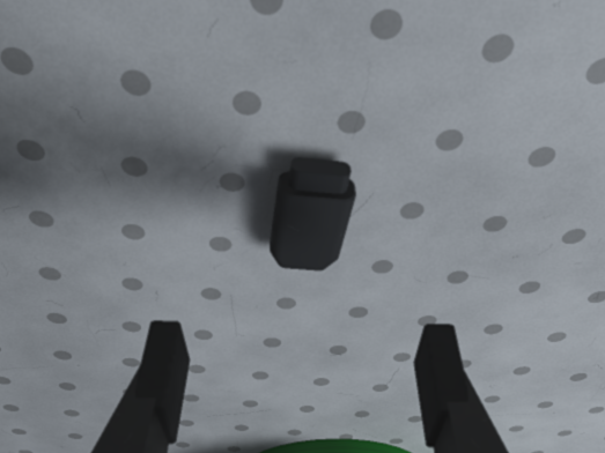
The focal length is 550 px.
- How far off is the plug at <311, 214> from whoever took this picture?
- 6.2 inches
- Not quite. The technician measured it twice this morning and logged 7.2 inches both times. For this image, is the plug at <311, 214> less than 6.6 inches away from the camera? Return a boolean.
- false
